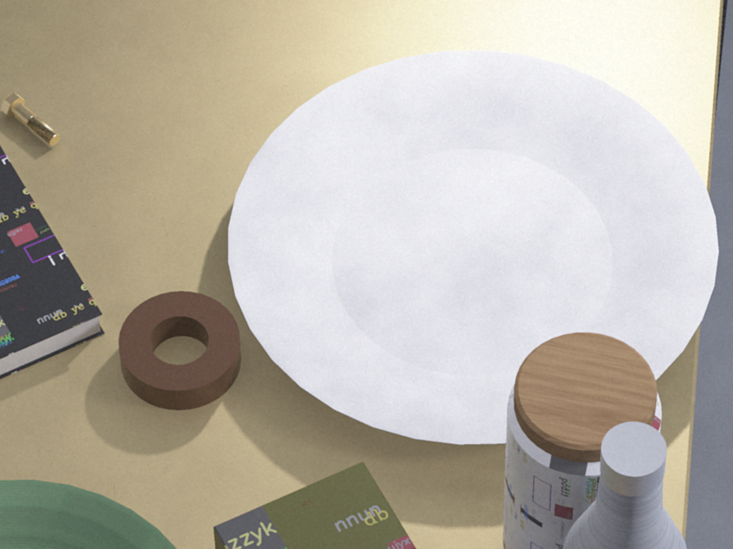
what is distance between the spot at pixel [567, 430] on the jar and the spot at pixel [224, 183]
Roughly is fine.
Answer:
0.4 metres
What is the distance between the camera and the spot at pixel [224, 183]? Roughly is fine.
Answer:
2 metres
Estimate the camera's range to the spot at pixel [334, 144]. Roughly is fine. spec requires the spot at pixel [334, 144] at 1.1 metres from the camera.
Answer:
2 metres
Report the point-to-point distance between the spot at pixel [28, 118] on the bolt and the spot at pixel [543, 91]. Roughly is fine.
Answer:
0.3 metres
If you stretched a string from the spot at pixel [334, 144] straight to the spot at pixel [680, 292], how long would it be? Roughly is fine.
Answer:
0.2 metres
